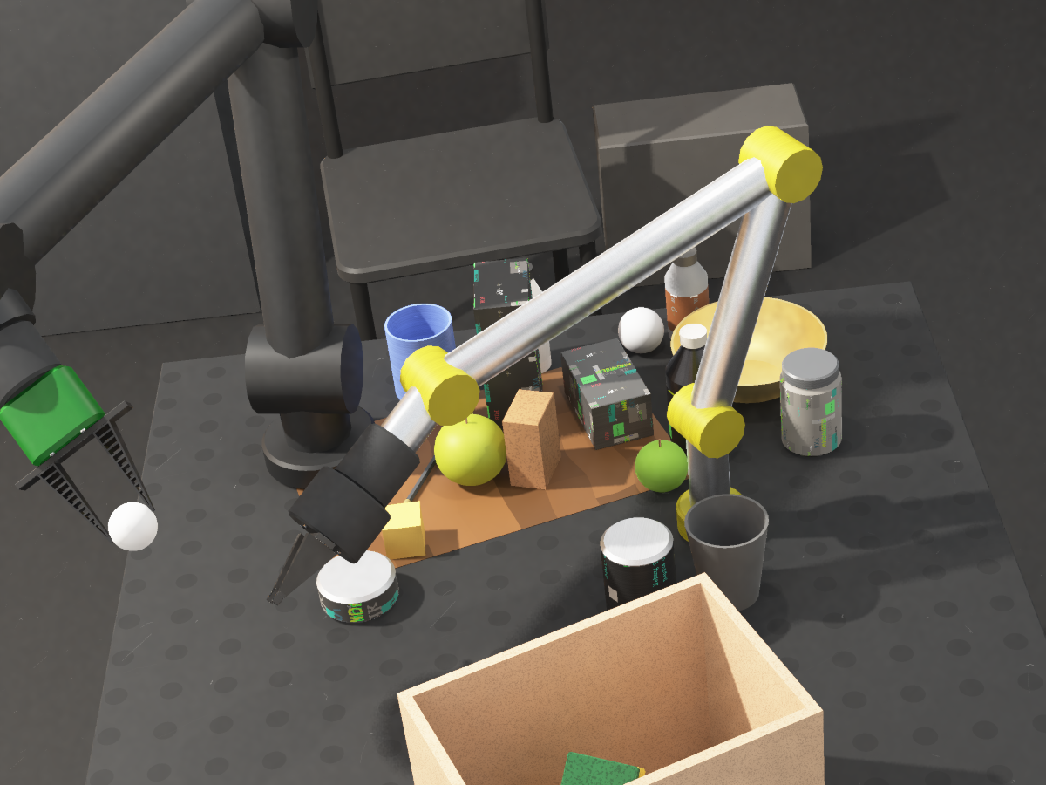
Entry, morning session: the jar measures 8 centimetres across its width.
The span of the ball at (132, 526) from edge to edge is 5 centimetres.
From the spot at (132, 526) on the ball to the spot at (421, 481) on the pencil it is 71 centimetres.
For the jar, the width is 8 centimetres.
